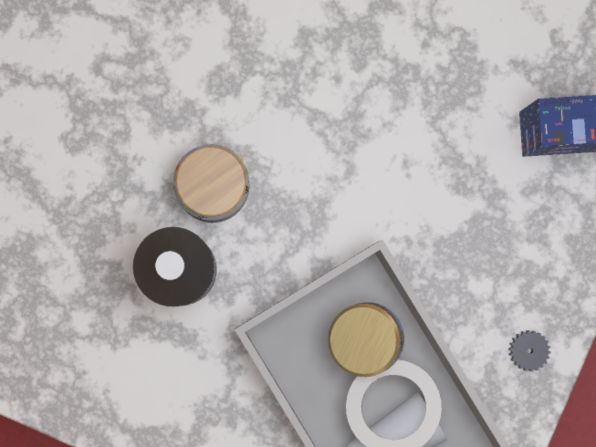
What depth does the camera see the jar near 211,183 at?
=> Depth: 2.3 m.
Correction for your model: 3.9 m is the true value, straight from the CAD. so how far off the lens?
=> Using the given value, 3.9 m.
